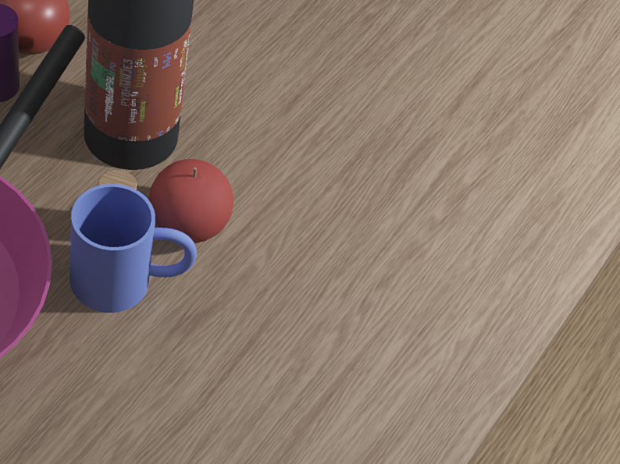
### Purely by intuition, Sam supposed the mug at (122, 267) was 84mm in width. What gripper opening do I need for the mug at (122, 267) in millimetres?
86mm

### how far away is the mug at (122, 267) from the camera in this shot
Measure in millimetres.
1111mm

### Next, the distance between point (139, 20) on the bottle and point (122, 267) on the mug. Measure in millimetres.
199mm

